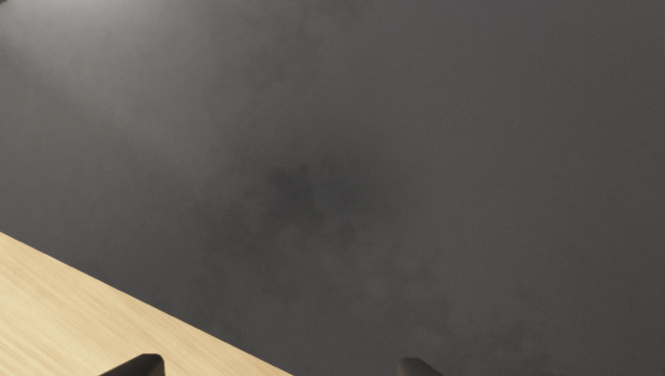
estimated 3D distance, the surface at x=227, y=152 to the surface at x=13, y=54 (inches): 3.6
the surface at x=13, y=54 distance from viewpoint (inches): 6.8
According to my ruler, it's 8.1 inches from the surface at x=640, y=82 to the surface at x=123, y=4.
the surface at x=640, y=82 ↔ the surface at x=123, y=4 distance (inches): 8.1
